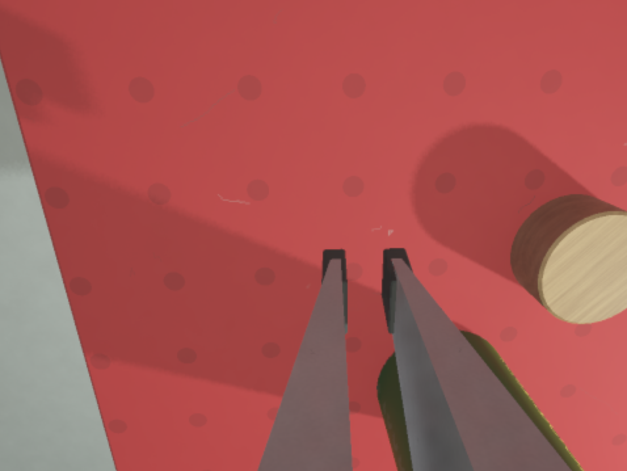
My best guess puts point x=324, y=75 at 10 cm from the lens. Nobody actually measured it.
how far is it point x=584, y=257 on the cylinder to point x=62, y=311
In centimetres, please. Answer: 126.5 cm
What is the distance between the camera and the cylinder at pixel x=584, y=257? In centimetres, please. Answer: 17.5 cm
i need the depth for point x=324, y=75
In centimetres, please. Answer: 17.1 cm
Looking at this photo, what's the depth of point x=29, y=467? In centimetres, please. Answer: 134.8 cm
